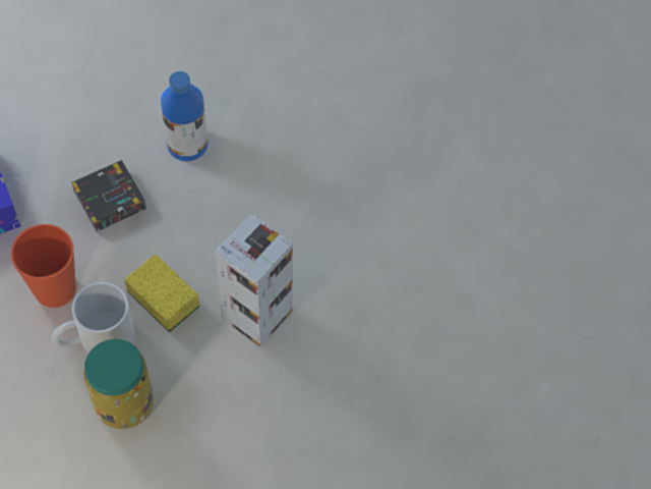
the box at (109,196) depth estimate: 1.94 meters
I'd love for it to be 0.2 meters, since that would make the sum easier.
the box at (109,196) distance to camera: 1.94 meters
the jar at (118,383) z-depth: 1.69 meters
